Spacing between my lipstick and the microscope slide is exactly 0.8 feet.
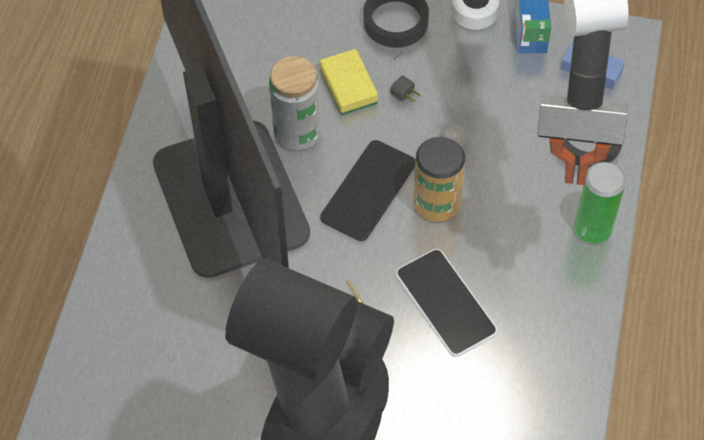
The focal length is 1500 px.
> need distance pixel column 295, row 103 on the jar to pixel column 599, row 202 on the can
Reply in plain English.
Straight-line distance, pixel column 295, row 103 on the jar to pixel column 599, row 202 on the can: 1.4 feet.
